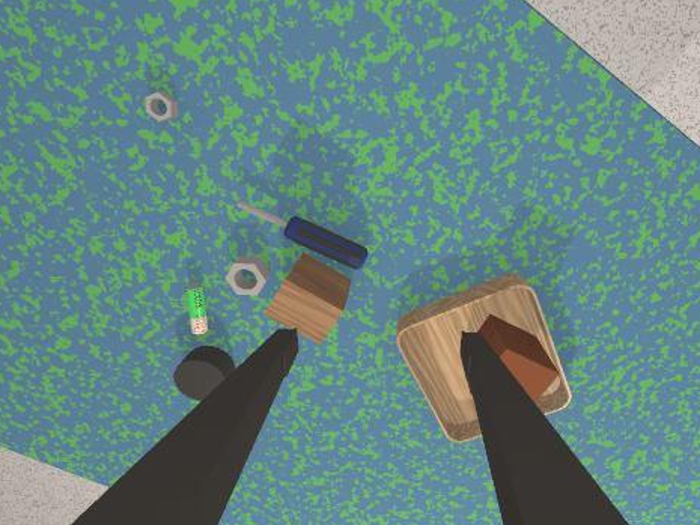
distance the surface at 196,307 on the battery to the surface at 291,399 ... 5.8 inches
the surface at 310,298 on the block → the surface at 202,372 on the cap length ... 6.5 inches
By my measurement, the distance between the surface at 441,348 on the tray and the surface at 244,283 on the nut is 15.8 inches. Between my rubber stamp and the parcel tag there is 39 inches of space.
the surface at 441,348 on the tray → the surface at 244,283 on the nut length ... 15.8 inches
